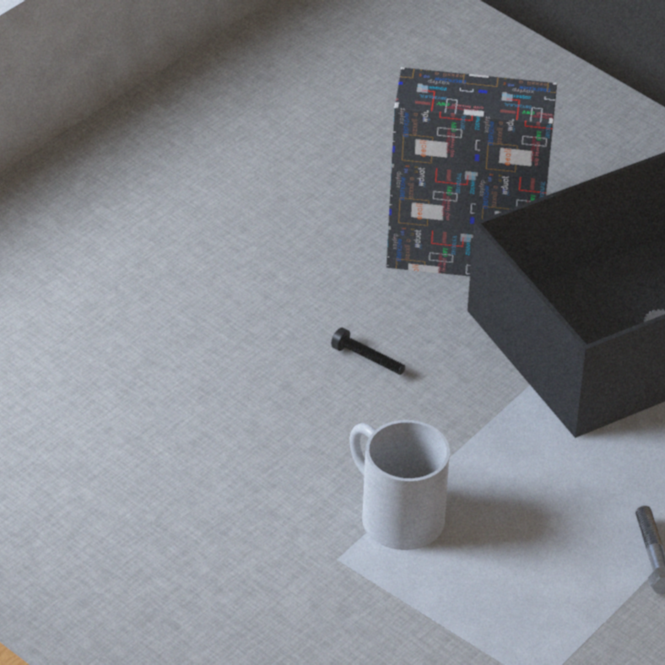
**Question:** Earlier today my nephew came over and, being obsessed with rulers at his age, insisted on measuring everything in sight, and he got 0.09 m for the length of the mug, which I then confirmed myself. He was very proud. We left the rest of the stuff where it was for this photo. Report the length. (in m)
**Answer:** 0.09 m

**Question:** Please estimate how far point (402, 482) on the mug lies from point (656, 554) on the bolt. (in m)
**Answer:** 0.19 m

